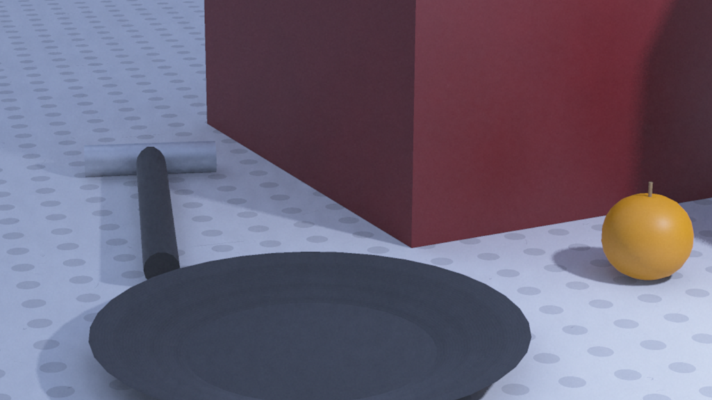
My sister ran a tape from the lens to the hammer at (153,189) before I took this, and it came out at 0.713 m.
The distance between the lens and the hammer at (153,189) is 0.713 m.
